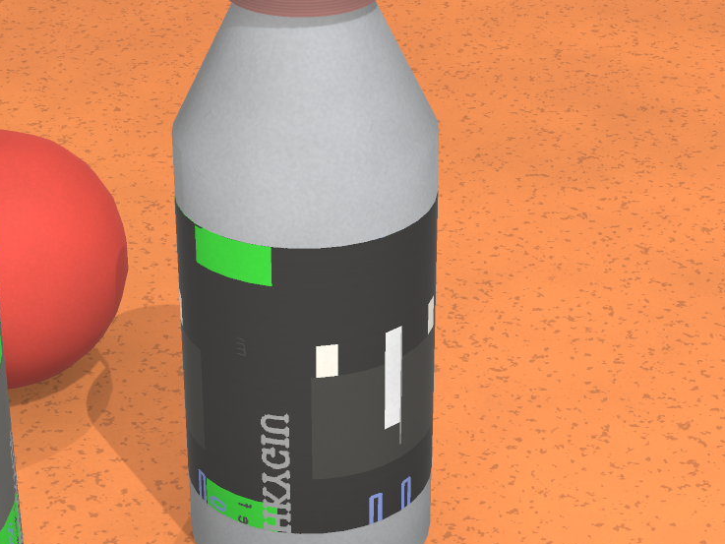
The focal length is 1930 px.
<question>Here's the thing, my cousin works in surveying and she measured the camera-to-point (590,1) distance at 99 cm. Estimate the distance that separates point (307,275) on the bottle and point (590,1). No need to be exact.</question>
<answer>approx. 52 cm</answer>
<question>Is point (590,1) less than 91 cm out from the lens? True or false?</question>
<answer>false</answer>
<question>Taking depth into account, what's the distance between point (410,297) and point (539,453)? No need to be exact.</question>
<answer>approx. 12 cm</answer>
